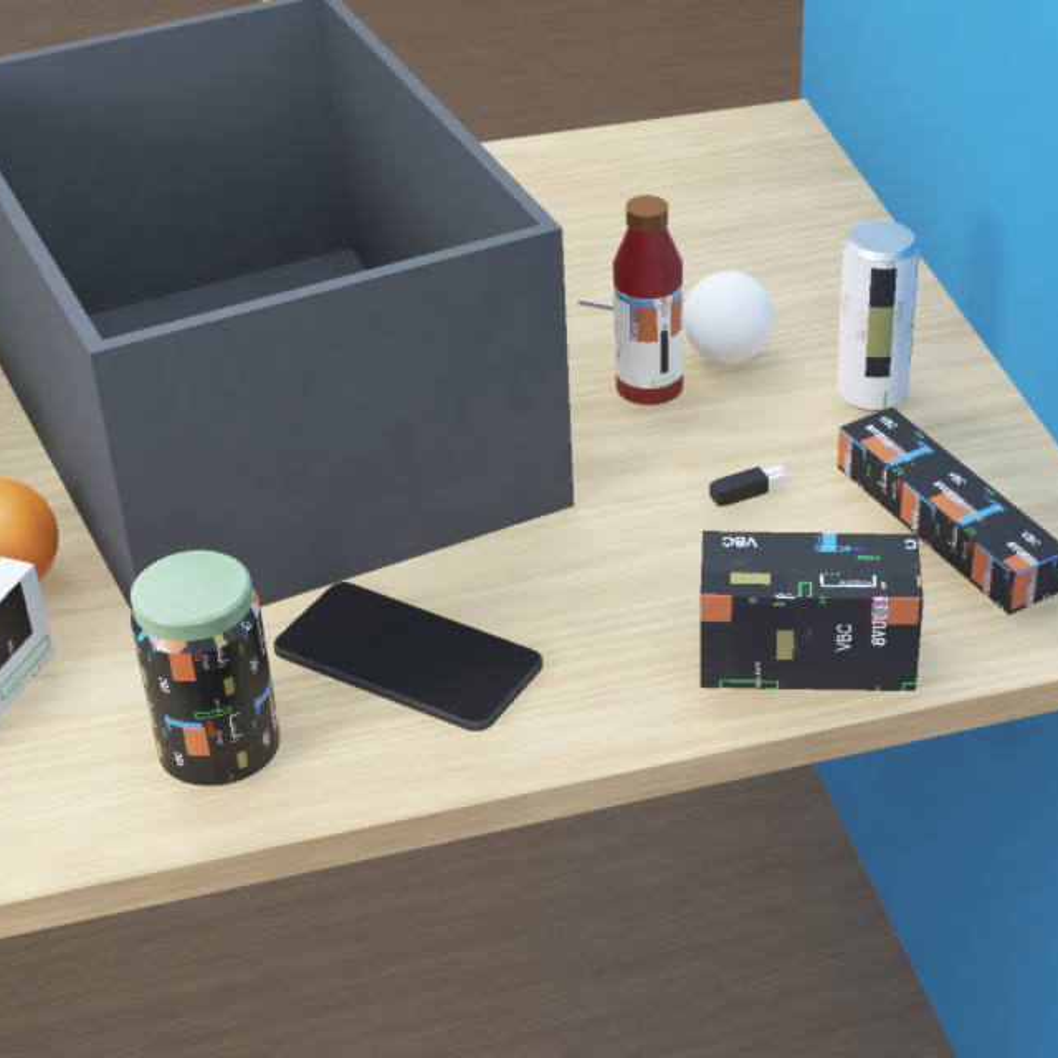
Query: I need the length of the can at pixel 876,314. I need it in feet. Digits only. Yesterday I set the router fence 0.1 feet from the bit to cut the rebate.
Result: 0.5
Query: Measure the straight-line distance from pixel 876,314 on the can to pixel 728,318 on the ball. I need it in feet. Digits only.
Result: 0.4
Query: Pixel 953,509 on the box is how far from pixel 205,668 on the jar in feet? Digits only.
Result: 1.6
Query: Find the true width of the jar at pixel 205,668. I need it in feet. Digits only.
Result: 0.2
